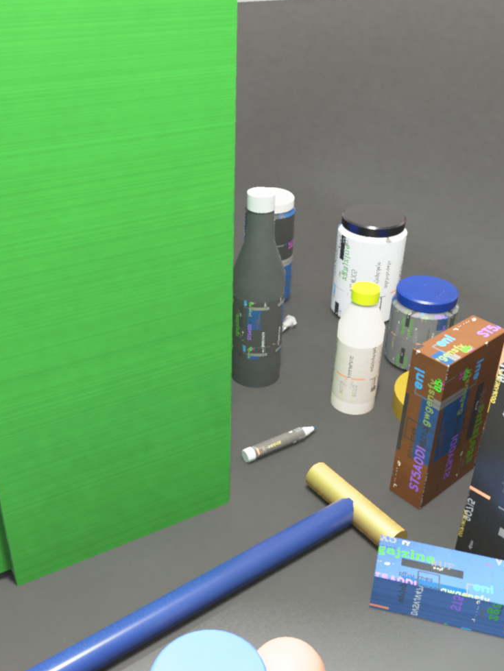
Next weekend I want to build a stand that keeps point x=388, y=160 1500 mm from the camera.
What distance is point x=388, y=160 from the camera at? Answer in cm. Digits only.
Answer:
162.1
